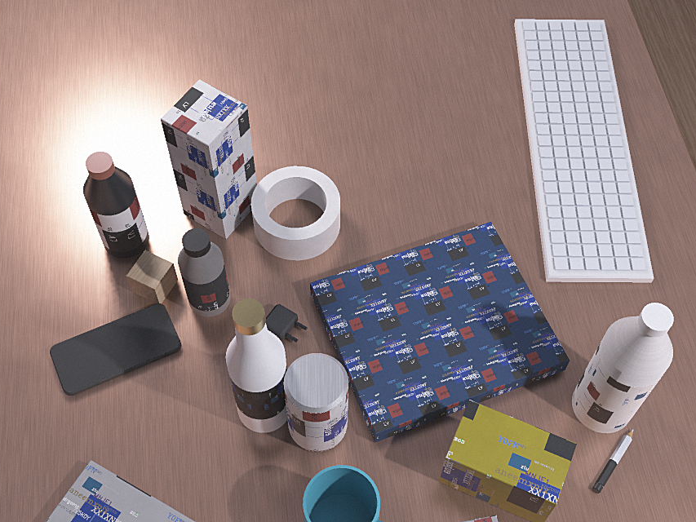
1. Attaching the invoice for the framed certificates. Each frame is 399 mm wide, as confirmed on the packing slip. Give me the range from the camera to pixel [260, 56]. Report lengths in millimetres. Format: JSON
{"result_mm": 1346}
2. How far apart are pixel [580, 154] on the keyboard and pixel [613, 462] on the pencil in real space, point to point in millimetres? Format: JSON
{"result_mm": 417}
